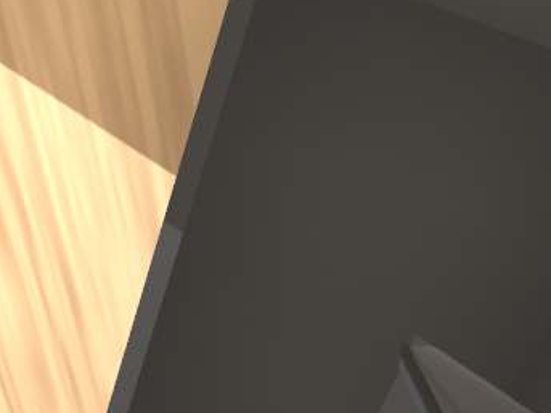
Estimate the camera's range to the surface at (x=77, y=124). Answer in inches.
Looks like 5.8 inches.
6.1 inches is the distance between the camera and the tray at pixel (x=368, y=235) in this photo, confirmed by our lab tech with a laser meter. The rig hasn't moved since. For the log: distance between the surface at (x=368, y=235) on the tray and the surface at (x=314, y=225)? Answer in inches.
0.5 inches
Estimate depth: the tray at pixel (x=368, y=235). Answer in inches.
That's given as 6.1 inches.
